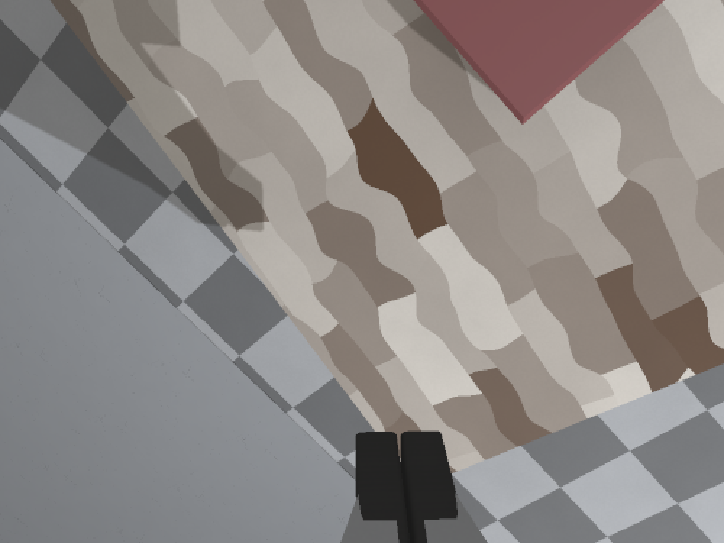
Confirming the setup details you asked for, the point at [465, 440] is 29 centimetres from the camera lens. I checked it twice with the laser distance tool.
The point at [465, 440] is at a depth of 29 centimetres.
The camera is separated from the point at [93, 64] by 24.8 centimetres.
